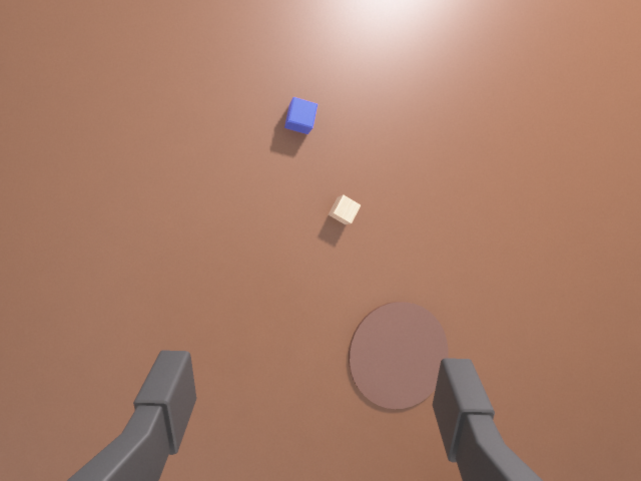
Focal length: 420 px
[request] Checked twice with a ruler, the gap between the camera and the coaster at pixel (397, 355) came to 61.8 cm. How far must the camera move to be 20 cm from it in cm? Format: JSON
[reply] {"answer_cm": 41.8}
